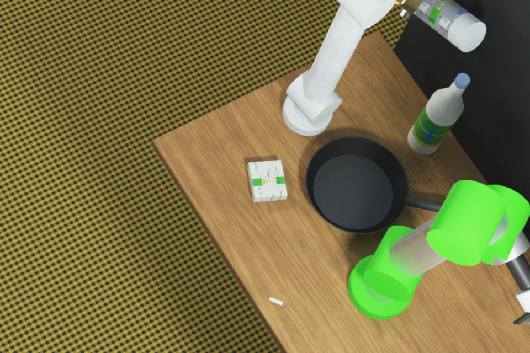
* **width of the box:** 0.08 m
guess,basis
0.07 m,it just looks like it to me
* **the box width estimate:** 0.08 m
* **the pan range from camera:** 2.78 m
